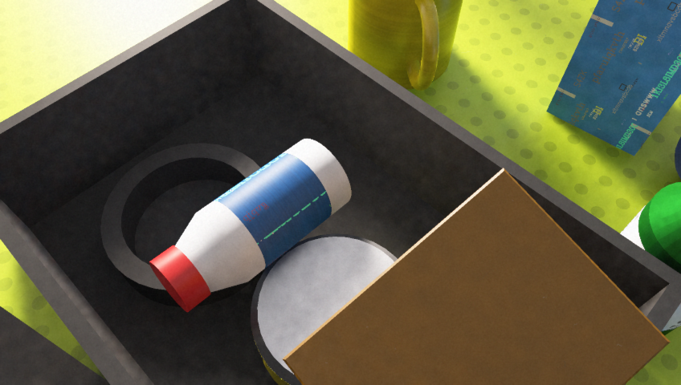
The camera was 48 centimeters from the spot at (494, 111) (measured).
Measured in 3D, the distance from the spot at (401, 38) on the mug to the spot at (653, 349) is 31 centimeters.
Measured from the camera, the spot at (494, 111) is 48 centimeters away.
